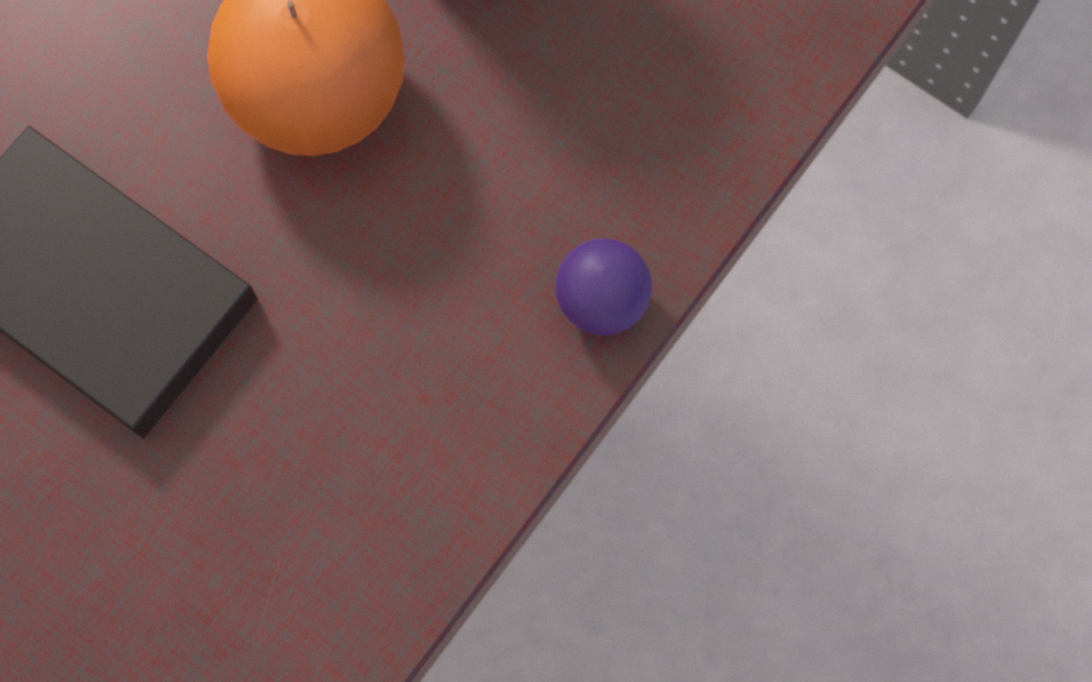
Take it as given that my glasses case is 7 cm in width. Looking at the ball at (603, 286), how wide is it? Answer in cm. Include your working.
Depth ≈ 67.8 cm
Edges: (556, 286), (651, 286)
Size in the image = 651 − 556 = 95 px
Focal length ≈ 1670 px
Physical size = depth × size in the image / focal length = 67.8 × 95 / 1670 = 3.9 cm
